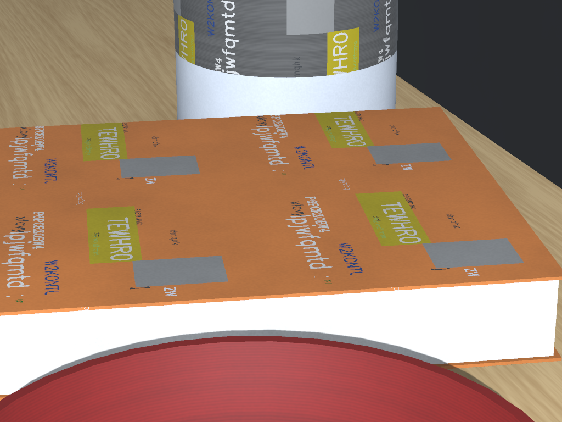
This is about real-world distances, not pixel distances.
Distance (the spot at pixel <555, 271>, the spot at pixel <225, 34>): 182 mm
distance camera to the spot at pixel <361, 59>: 576 mm
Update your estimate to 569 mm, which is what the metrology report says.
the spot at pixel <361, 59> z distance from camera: 569 mm
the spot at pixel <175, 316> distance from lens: 420 mm
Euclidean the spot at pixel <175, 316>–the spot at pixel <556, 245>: 157 mm
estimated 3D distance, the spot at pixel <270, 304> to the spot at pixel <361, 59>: 171 mm
